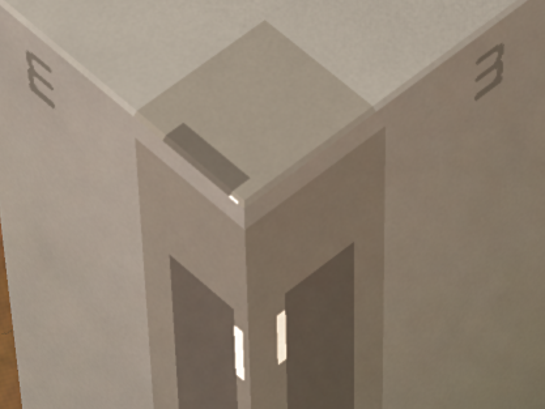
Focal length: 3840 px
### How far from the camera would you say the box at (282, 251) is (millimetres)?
640 millimetres

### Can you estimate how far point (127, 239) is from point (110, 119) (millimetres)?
31 millimetres

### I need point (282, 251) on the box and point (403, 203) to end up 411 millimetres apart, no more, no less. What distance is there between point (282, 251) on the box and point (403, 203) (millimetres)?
30 millimetres

